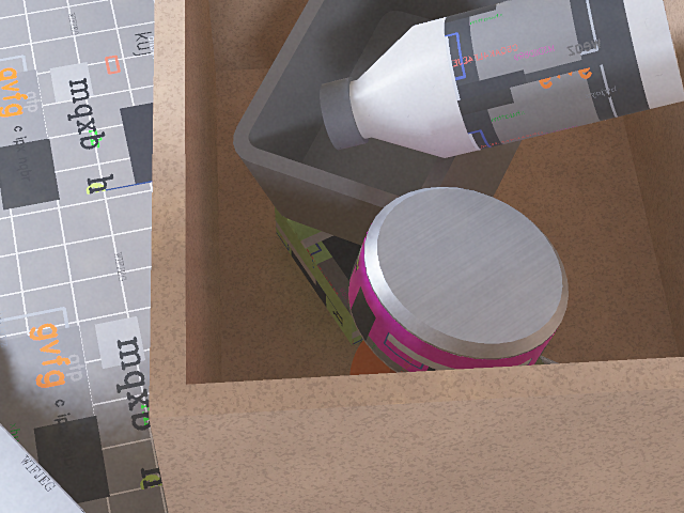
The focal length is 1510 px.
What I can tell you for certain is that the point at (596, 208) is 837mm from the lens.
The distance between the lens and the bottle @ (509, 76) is 621mm.
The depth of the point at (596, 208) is 837mm.
